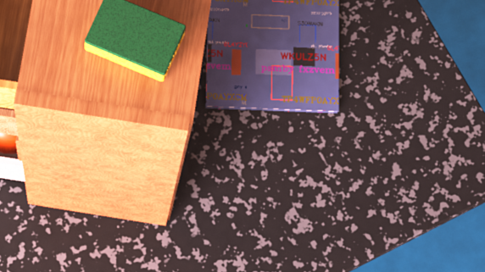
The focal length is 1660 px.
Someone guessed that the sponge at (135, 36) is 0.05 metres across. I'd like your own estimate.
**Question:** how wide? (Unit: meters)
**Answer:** 0.06 metres

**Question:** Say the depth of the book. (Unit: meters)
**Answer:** 2.16 metres

